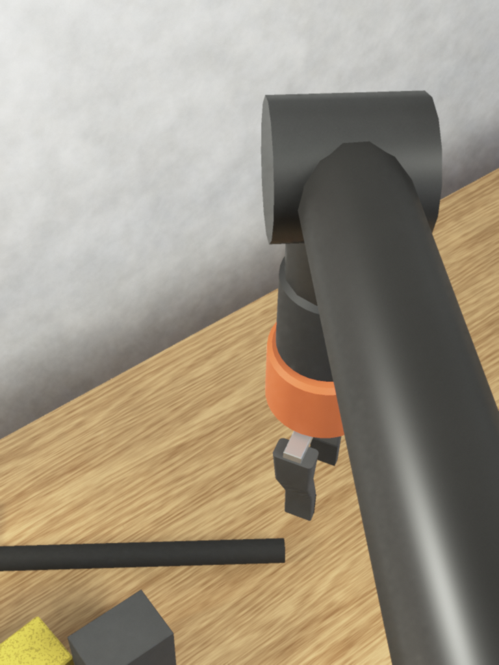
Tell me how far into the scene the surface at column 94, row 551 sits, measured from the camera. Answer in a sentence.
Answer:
The range from the camera to the surface at column 94, row 551 is 105 cm.
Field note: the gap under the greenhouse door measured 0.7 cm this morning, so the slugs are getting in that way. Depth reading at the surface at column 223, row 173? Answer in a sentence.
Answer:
The distance from the camera to the surface at column 223, row 173 is 144.2 cm.
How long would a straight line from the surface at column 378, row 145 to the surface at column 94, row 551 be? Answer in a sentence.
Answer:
The vector from the surface at column 378, row 145 to the surface at column 94, row 551 has a length of 69.5 cm.
